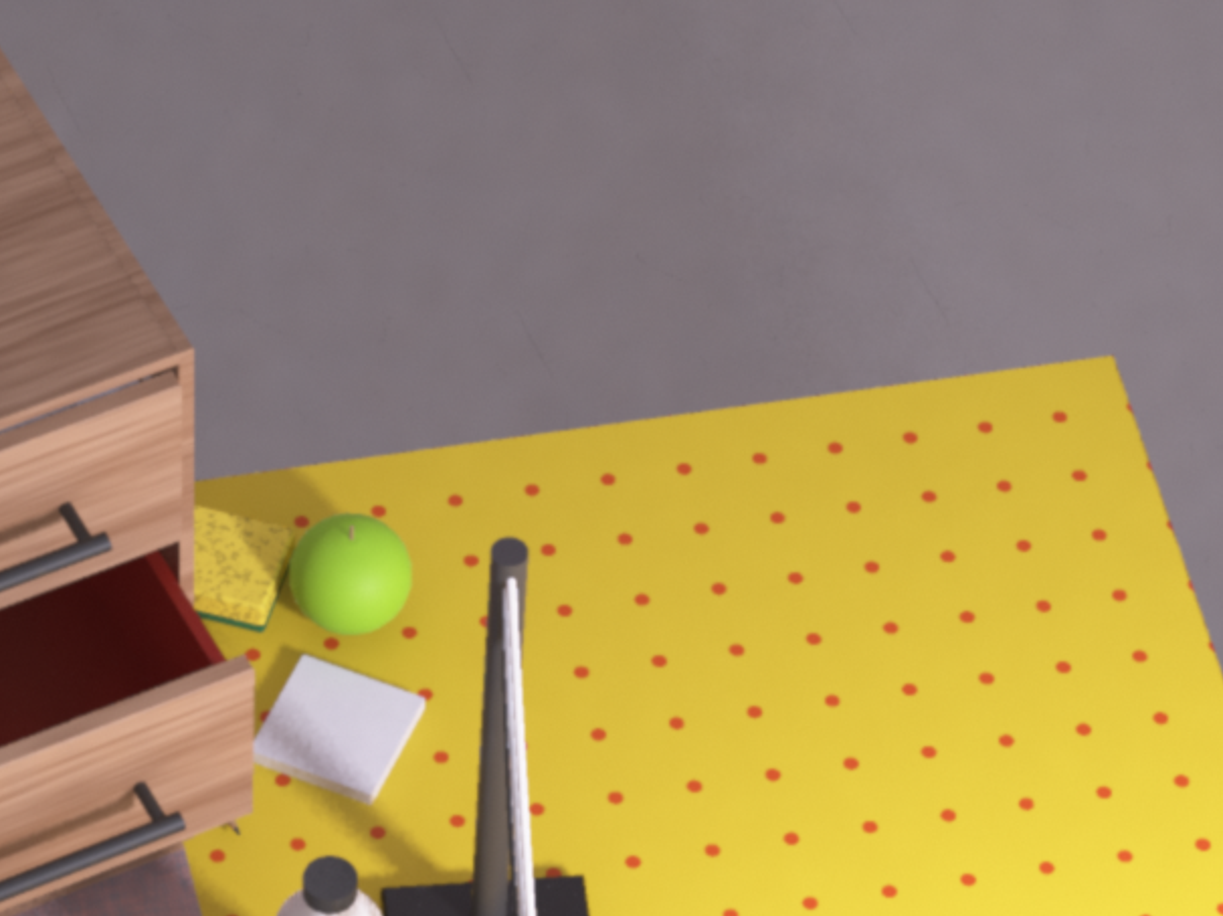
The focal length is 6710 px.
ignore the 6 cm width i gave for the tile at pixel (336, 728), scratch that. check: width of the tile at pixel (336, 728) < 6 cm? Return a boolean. false
